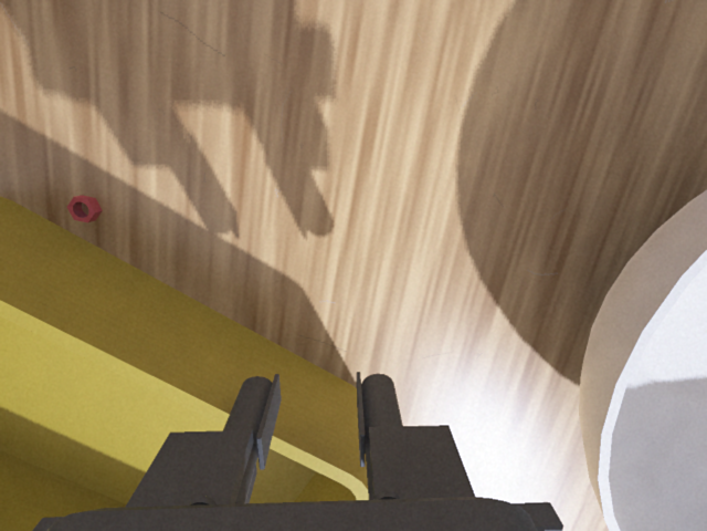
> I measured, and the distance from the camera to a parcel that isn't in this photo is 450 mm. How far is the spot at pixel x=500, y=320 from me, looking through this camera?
171 mm, roughly.
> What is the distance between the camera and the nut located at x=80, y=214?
154 mm from the camera.
